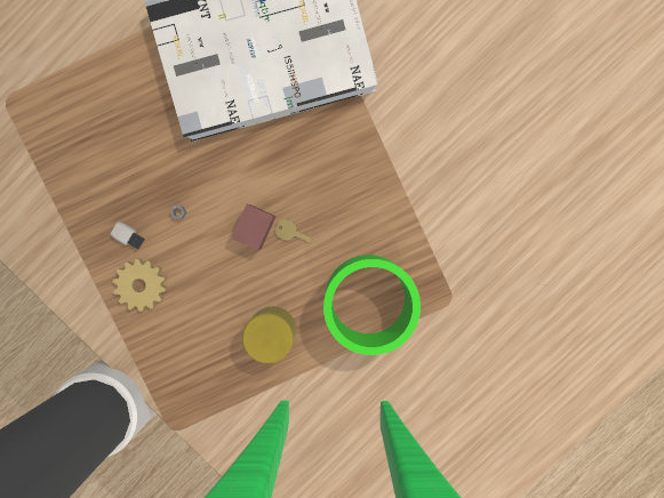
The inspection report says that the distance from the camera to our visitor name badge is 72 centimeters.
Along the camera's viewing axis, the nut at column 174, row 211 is 43.6 centimeters out.
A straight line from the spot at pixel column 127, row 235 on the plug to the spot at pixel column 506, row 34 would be 43.7 centimeters long.
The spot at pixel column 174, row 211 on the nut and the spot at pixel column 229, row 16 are 19.8 centimeters apart.
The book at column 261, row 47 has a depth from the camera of 40.5 centimeters.
